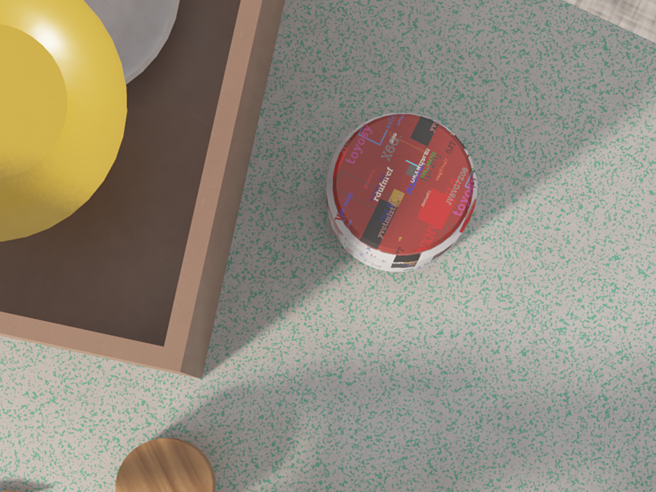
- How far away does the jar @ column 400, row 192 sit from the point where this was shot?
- 1070 millimeters from the camera.
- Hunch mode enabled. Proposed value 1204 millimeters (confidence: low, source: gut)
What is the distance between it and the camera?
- 1070 millimeters from the camera.
